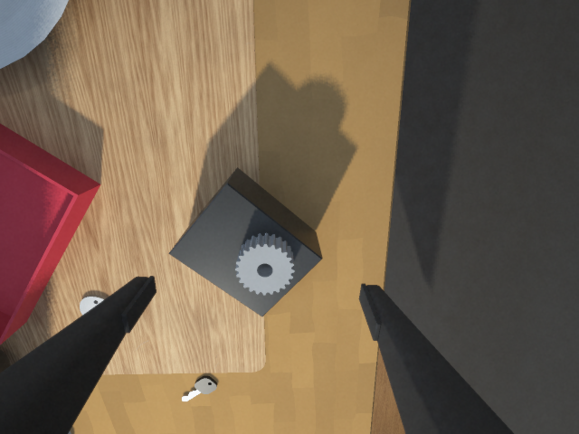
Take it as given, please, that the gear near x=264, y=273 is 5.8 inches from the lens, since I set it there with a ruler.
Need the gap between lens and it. 5.8 inches
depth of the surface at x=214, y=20 Approx. 5.7 inches
